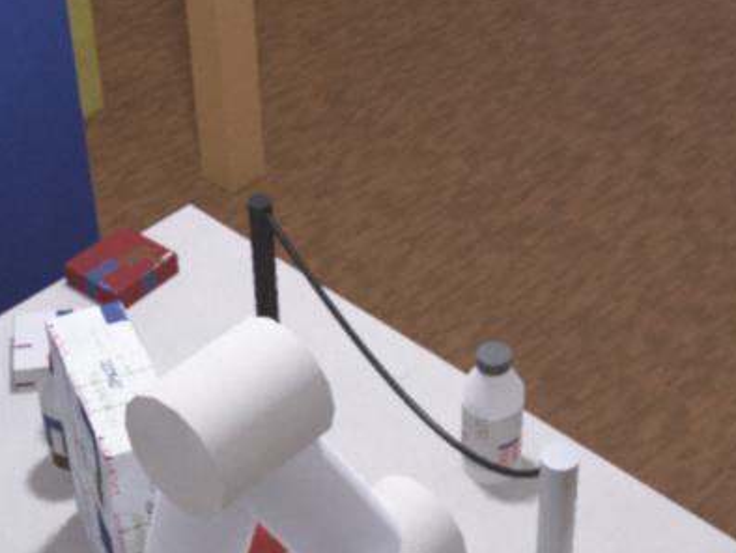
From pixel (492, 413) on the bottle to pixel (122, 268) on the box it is 1.5 ft.
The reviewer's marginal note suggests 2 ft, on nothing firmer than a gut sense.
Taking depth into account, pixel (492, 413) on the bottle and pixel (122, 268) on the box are 1.5 ft apart.
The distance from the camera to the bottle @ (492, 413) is 5.4 ft.
